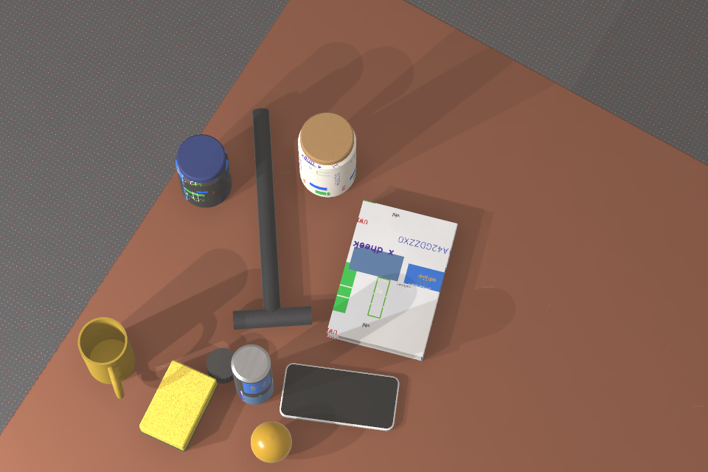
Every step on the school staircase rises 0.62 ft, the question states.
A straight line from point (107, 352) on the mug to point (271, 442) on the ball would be 0.9 ft long.
